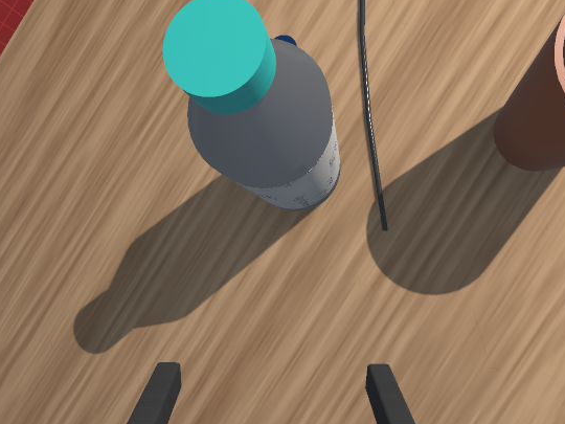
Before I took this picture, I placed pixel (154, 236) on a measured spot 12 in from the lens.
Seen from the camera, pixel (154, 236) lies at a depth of 12 in.
